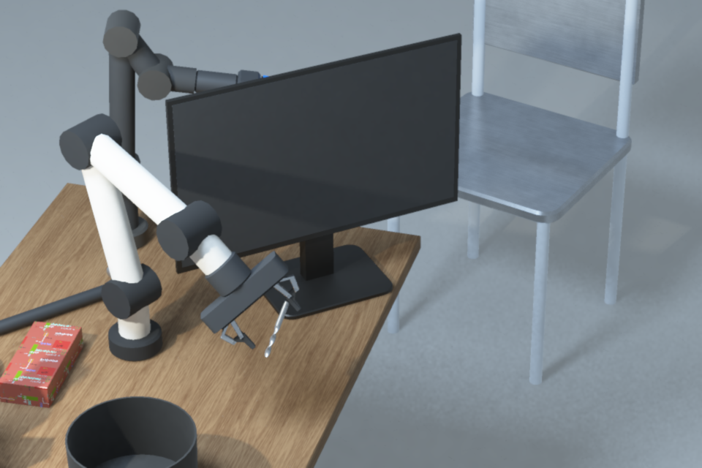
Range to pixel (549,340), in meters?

Depth: 4.79 meters.

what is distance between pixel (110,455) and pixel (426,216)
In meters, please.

approx 2.14 meters

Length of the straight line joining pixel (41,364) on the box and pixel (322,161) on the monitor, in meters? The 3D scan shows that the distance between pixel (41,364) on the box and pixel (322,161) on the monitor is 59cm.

It comes to 0.59 meters.

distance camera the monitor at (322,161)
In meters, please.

3.51 meters from the camera.

